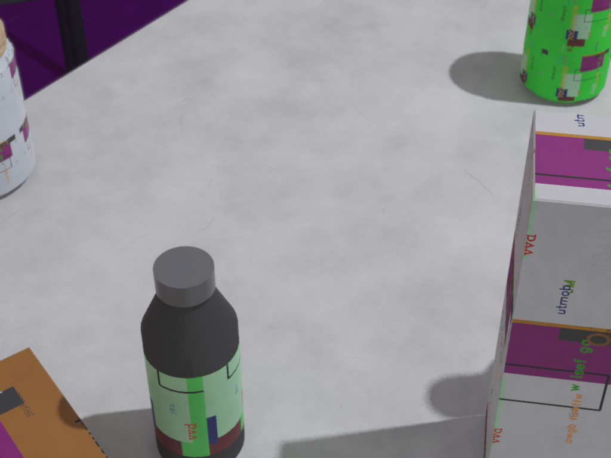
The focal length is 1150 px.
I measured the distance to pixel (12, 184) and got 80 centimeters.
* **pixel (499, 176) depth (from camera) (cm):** 82
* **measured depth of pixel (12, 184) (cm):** 80
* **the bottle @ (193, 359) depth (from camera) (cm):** 57
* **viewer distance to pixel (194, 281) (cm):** 55
